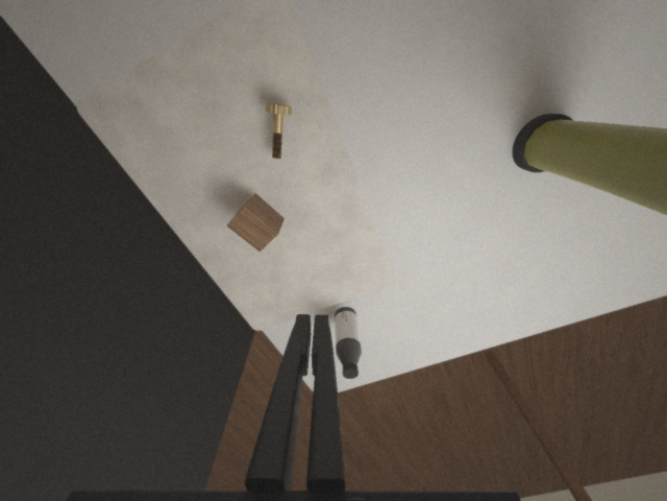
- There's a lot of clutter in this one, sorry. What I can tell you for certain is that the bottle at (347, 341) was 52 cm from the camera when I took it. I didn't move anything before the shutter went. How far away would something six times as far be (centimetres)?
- 312 cm
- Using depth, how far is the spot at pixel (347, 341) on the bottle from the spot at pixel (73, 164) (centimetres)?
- about 88.1 cm
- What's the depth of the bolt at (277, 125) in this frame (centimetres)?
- about 39.6 cm
